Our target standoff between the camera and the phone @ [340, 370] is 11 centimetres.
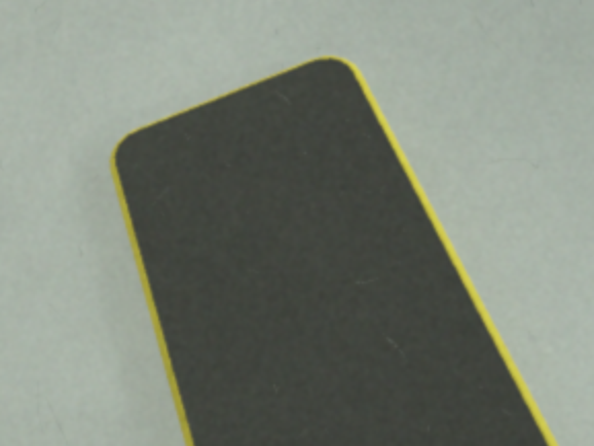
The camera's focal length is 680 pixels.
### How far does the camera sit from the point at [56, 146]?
Approximately 18.6 centimetres.

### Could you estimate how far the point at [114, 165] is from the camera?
Maybe 17.2 centimetres.

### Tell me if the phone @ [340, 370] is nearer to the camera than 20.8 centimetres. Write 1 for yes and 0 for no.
1

